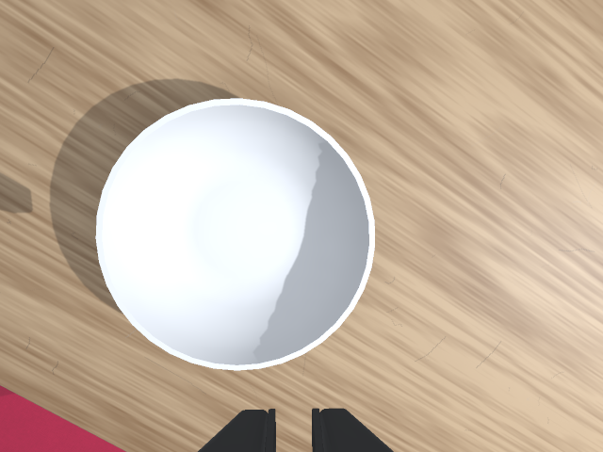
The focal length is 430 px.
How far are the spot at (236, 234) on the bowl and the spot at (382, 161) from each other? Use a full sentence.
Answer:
The straight-line distance between the spot at (236, 234) on the bowl and the spot at (382, 161) is 9.4 centimeters.
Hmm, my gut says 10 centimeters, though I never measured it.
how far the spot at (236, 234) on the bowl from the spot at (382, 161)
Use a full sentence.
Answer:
Measured point to point, the spot at (236, 234) on the bowl and the spot at (382, 161) are 9.4 centimeters apart.
